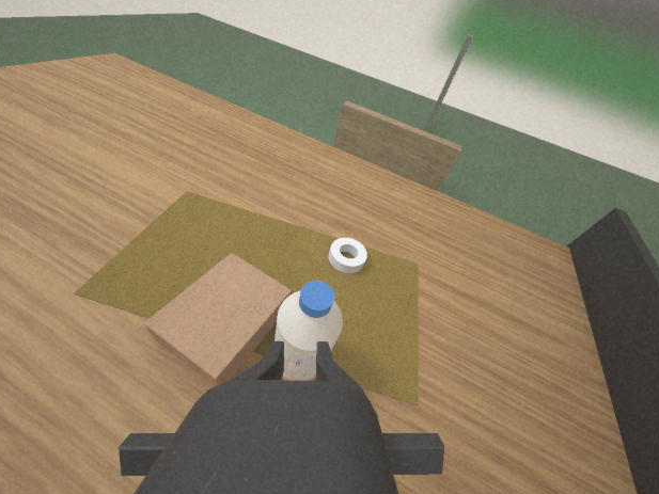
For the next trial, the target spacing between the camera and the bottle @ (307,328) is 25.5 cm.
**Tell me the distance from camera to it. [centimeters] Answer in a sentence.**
In camera coordinates, the bottle @ (307,328) has a depth of 23.4 cm.

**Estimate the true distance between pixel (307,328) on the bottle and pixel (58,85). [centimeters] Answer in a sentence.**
The 3D distance between pixel (307,328) on the bottle and pixel (58,85) comes to 89.1 cm.

